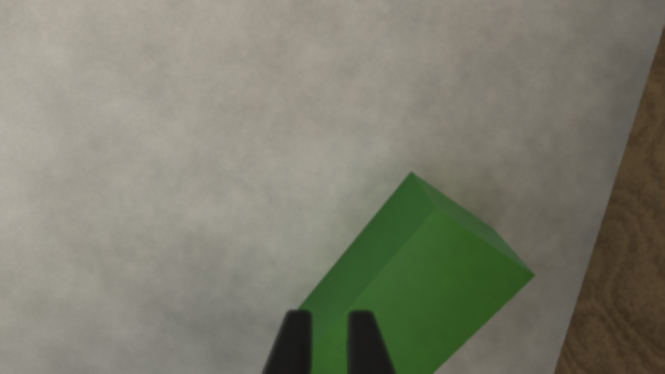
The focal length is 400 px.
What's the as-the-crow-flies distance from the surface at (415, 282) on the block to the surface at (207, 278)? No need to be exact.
4 inches

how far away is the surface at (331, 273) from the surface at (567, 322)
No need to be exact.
5 inches

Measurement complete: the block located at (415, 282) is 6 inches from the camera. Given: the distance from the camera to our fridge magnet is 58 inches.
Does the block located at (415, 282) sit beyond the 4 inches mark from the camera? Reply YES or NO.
YES

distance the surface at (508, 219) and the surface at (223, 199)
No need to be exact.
5 inches

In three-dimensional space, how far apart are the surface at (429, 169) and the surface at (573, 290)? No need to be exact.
4 inches

